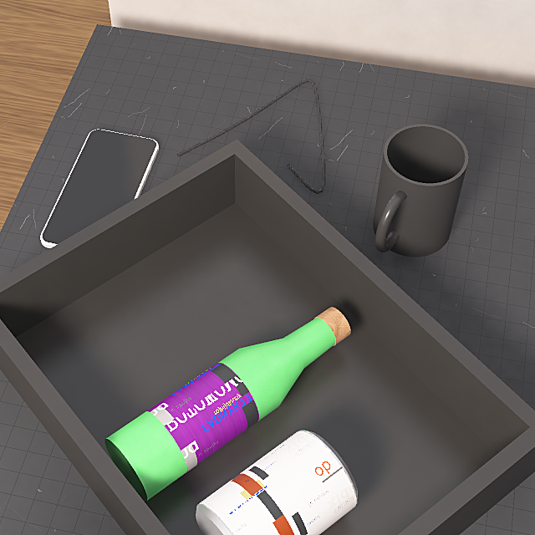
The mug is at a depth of 94.9 cm.
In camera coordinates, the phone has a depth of 106.8 cm.
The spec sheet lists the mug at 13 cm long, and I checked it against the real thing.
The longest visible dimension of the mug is 13 cm.
